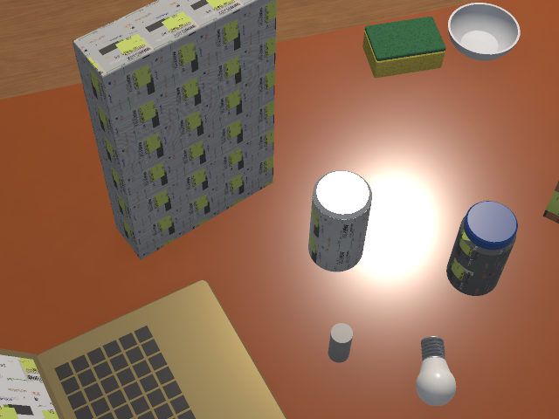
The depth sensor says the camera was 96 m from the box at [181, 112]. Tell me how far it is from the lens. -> About 95.7 centimetres, going by the photo. Is 96 m a typo?
